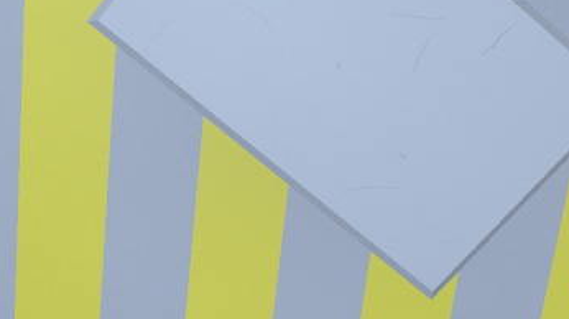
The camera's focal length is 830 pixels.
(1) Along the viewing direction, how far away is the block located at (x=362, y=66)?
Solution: 0.1 metres
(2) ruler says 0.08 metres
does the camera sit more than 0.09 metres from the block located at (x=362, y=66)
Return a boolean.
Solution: false
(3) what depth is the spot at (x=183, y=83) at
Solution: 0.08 metres
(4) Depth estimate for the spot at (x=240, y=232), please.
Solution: 0.13 metres
